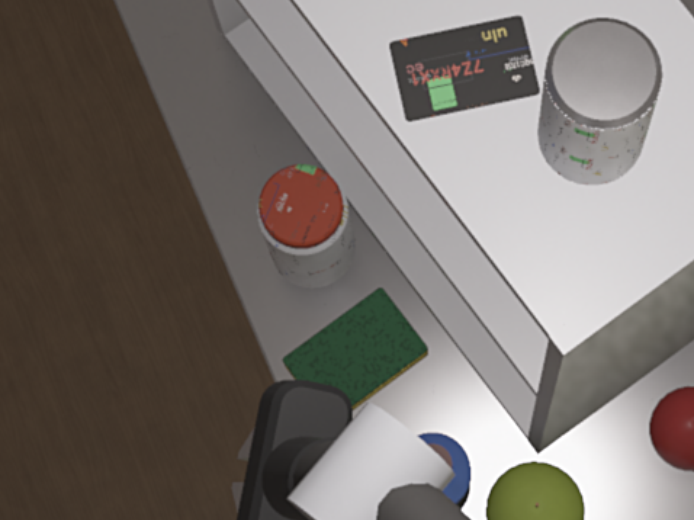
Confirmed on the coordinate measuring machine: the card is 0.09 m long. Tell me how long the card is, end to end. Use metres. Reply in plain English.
Along its longest axis, the card measures 0.09 m.
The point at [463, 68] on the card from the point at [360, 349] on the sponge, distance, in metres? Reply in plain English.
Between the point at [463, 68] on the card and the point at [360, 349] on the sponge, the distance is 0.44 m.
